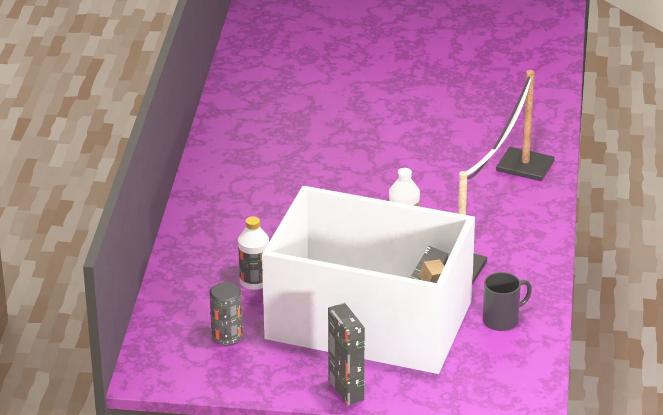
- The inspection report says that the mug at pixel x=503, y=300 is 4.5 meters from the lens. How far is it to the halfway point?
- 2.25 meters
